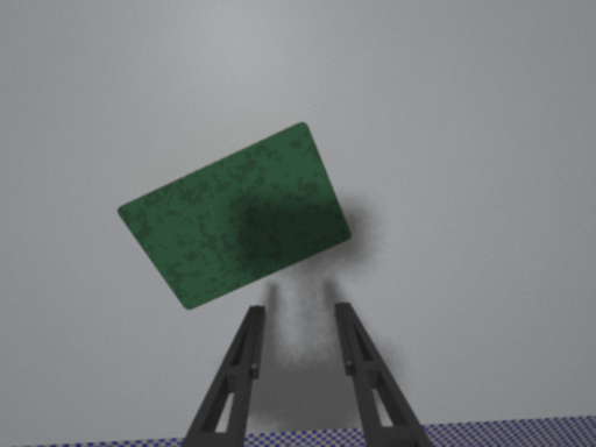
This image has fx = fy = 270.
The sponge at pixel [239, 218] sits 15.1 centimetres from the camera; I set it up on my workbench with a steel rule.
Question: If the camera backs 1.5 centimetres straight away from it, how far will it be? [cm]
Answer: 16.6

